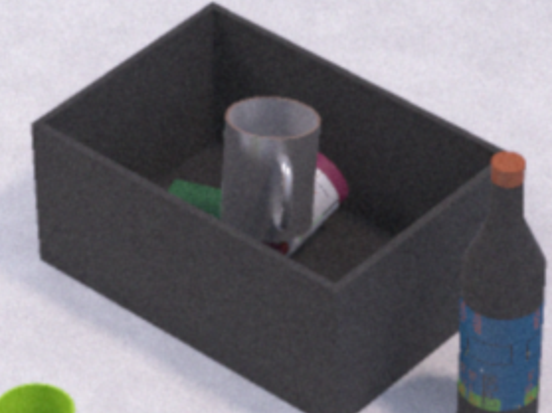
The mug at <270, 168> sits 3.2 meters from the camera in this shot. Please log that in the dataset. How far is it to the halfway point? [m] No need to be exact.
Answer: That would be 1.6 meters.
